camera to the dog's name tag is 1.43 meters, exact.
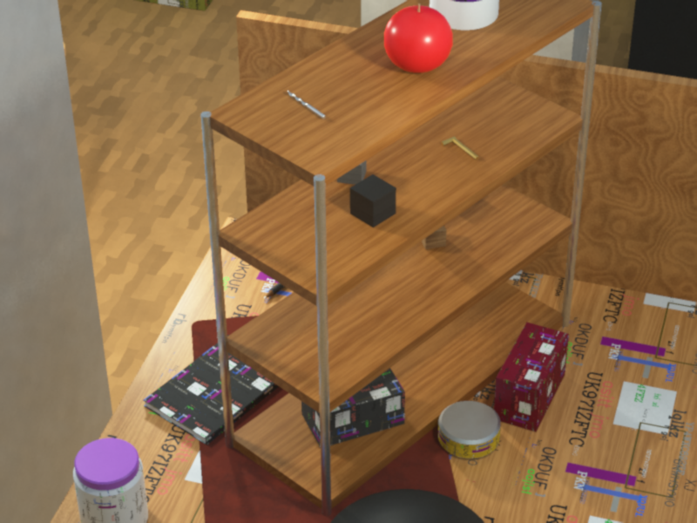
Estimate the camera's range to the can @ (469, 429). 2.29 meters
